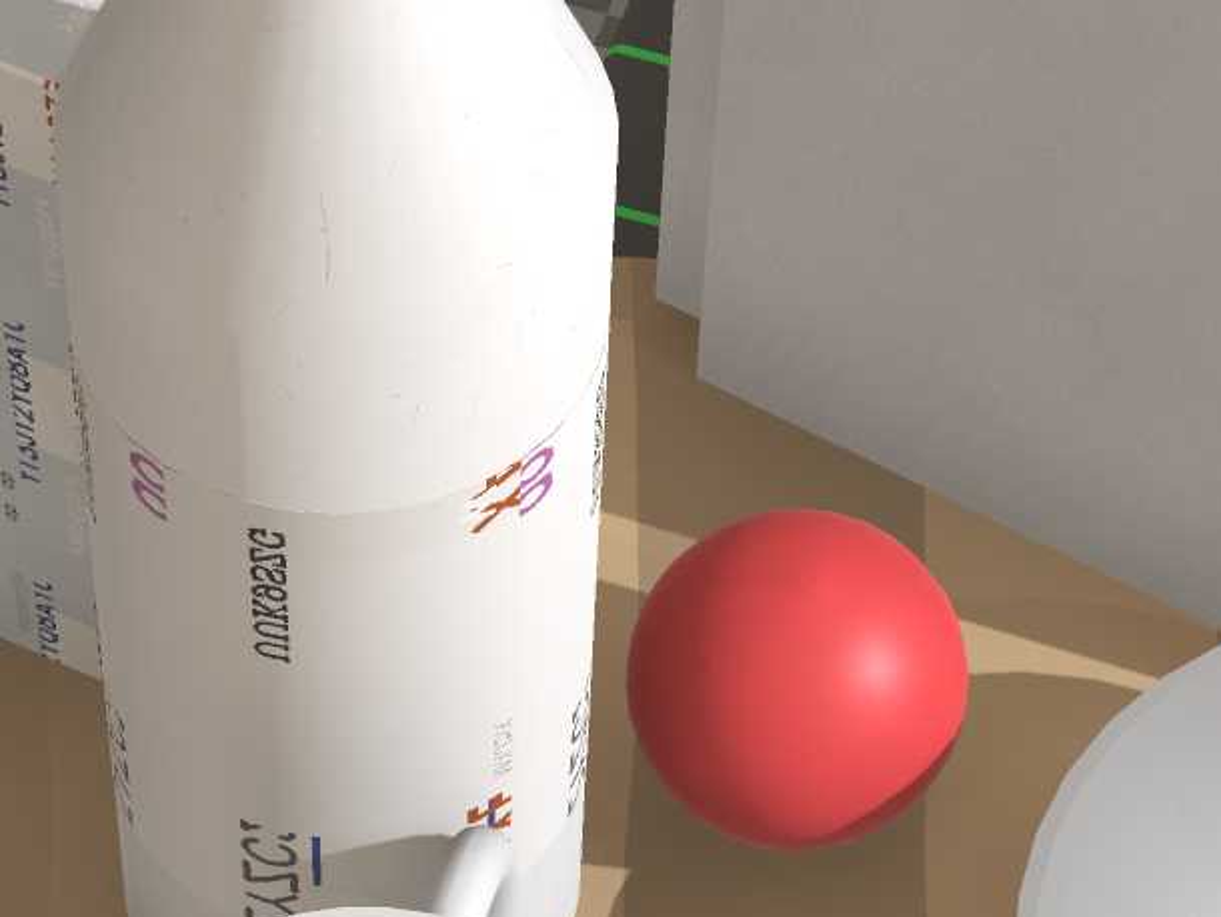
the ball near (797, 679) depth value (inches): 29
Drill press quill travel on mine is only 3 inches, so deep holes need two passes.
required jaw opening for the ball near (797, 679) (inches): 2
